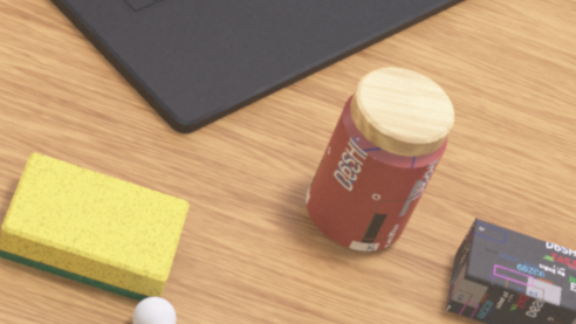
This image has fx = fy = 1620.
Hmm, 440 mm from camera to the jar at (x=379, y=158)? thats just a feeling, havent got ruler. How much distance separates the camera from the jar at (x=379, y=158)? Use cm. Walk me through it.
Physical size ≈ 6.0 cm
Edges: (331, 138), (428, 179)
Apparent size = sqrt((428 - 331)^2 + (179 - 138)^2) = 105 px
Depth = focal length * physical size / apparent size = 1620 * 6.0 / 105 = 92.6 cm
